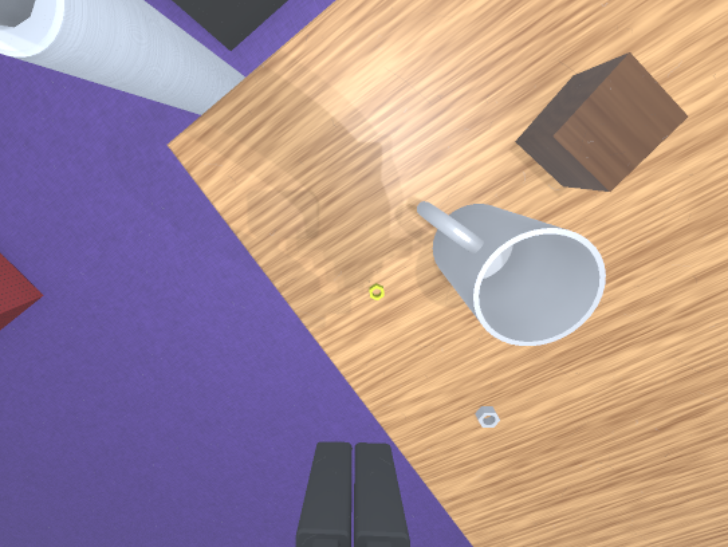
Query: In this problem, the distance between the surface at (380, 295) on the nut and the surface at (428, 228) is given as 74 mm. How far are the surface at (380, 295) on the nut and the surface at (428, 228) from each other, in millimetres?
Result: 74 mm
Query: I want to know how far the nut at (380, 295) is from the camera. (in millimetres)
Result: 315 mm
